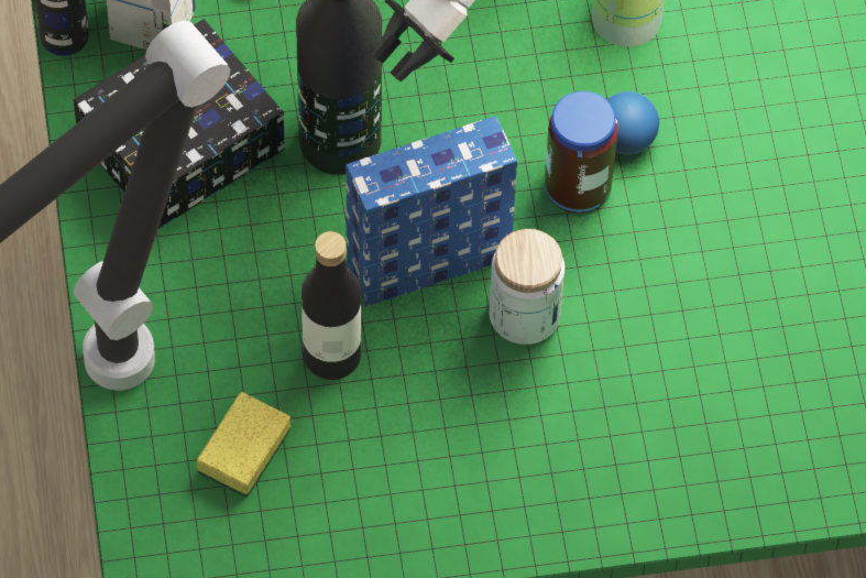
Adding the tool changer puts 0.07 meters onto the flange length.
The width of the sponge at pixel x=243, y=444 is 0.06 meters.
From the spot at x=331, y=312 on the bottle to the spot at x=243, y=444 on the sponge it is 0.17 meters.
